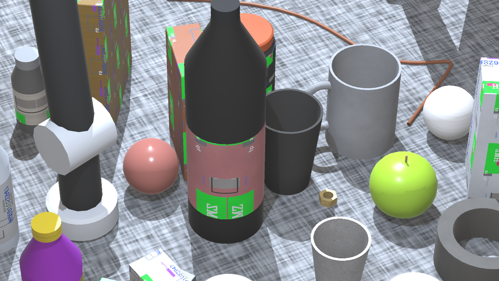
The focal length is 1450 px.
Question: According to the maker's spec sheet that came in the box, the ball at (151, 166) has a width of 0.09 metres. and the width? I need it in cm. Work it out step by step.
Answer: Actual size ≈ 9.0 cm (from the question)
There's nothing to calculate: the width is 9.0 cm.
